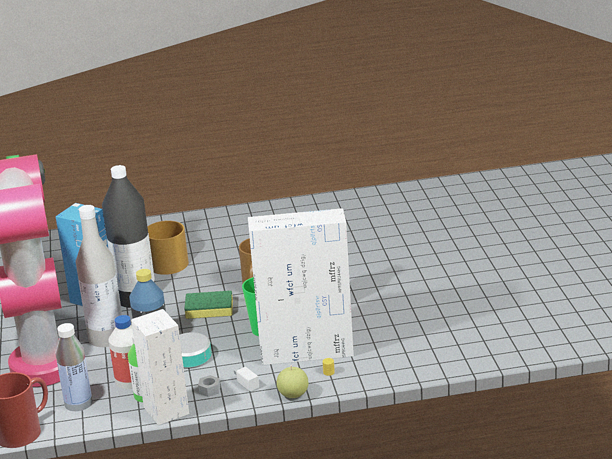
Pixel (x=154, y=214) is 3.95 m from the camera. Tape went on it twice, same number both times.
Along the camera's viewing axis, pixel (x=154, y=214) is 3.95 m out.
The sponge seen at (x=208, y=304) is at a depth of 2.36 m.
